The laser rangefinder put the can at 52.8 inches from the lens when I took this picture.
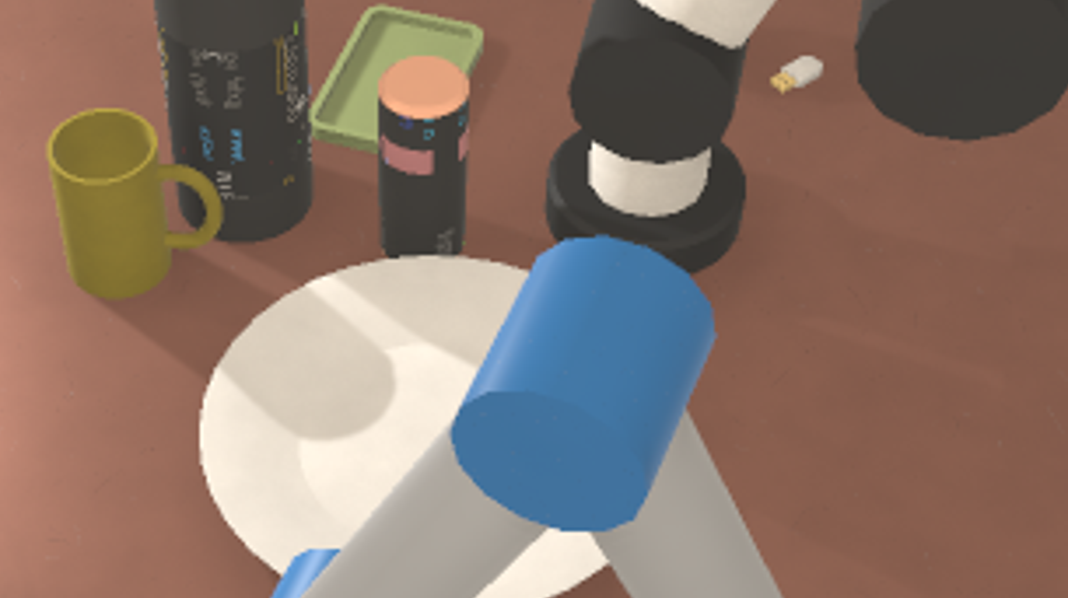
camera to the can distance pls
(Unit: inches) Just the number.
52.8
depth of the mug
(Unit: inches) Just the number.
53.7
